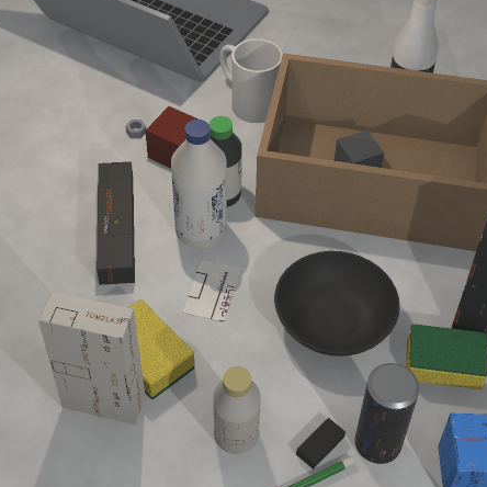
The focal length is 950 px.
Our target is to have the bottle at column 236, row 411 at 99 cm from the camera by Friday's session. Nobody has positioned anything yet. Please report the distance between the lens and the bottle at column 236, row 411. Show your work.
Real span ≈ 4.7 cm
Edges: (214, 410), (259, 410)
Apparent span = 259 − 214 = 45 px
Depth = focal length × real span / apparent span = 950 × 4.7 / 45 = 99.2 cm
